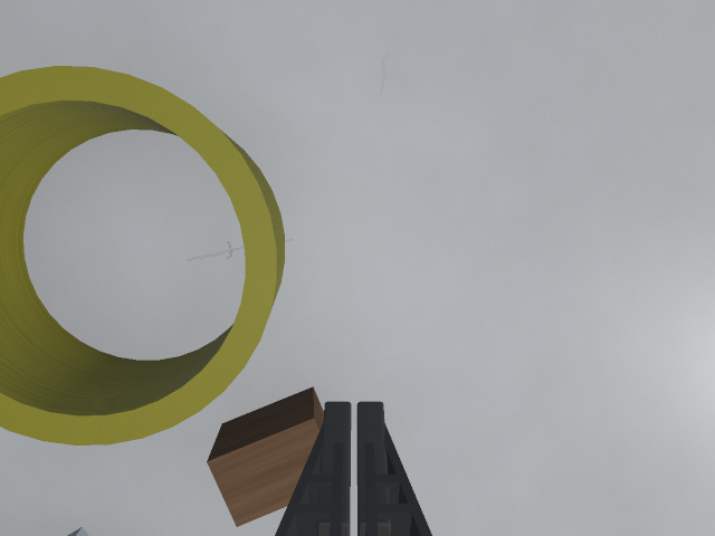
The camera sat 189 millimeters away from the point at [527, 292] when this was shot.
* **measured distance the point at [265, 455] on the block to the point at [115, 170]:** 102 millimeters
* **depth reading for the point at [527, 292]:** 189 millimeters
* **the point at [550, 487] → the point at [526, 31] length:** 163 millimeters
